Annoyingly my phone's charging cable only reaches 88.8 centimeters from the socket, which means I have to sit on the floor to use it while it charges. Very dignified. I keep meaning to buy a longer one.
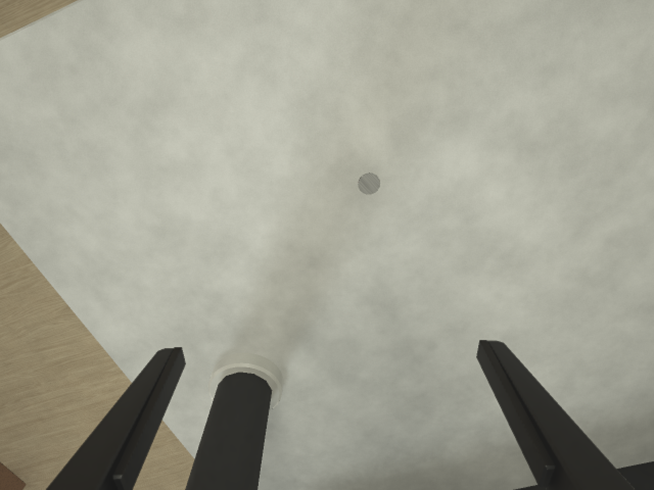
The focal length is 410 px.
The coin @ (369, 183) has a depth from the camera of 38.6 centimeters.
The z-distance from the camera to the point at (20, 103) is 35.5 centimeters.
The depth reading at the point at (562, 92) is 34.9 centimeters.
